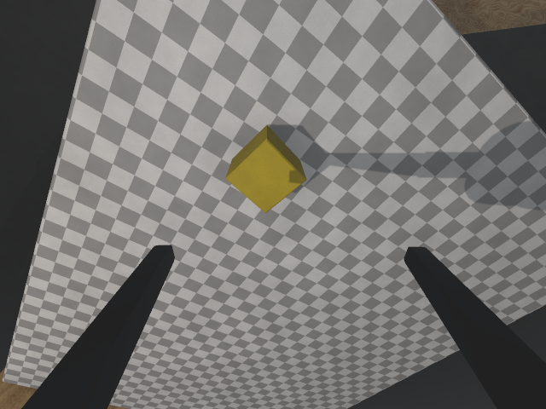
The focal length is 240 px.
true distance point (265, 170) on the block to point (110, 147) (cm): 15
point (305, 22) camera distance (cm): 18
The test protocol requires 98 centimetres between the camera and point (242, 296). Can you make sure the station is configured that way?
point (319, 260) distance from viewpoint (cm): 30
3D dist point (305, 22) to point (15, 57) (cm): 131
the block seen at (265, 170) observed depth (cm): 19
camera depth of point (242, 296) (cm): 33
